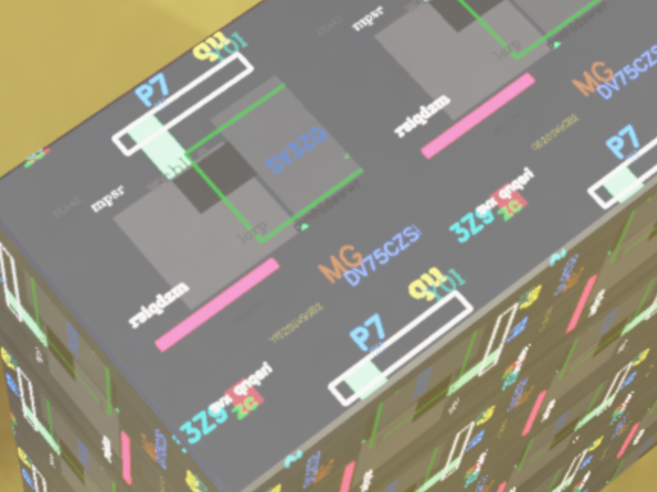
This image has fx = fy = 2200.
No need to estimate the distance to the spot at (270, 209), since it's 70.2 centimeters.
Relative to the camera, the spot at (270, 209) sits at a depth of 70.2 centimeters.
